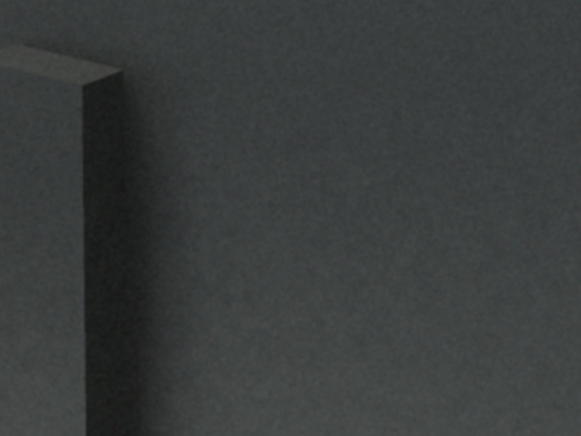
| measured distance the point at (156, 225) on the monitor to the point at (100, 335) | 0.05 meters |
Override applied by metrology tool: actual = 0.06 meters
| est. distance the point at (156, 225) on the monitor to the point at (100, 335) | 0.06 meters |
